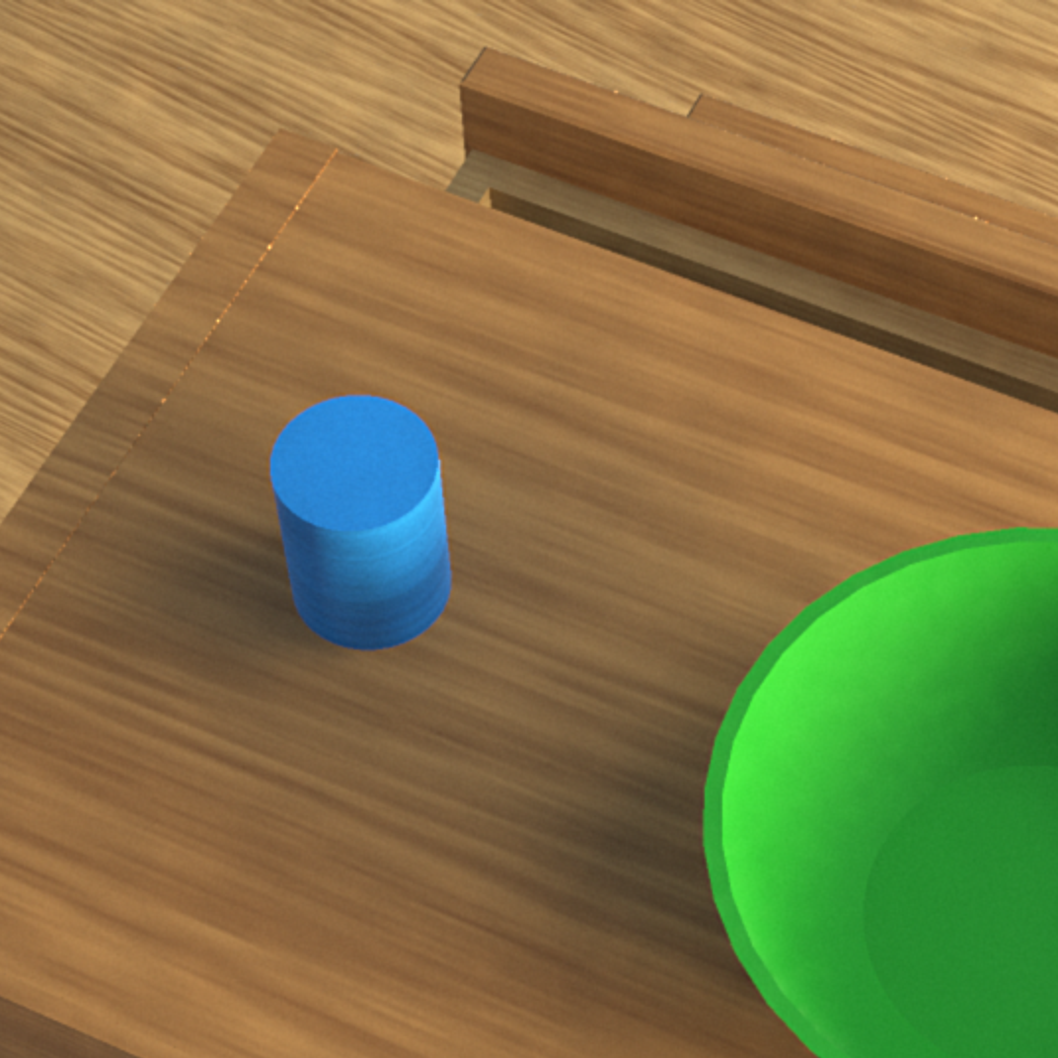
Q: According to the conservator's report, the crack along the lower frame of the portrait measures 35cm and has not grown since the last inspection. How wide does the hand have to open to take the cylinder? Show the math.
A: Distance: about 54.6 cm
Edge pixels: (282, 532), (442, 512)
Size in pixels = sqrt((442 - 282)^2 + (532 - 512)^2) = 161 px
Focal length: about 3170 px
Physical size = distance * size in pixels / focal length = 54.6 * 161 / 3170 = 2.8 cm
